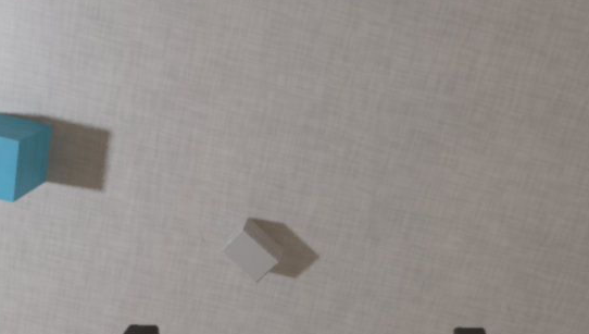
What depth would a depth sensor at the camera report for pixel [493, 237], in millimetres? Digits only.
507
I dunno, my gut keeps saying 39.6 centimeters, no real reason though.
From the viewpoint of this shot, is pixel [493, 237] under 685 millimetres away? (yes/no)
yes
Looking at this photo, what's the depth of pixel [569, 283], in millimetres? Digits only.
512
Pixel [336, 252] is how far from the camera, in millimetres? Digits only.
525
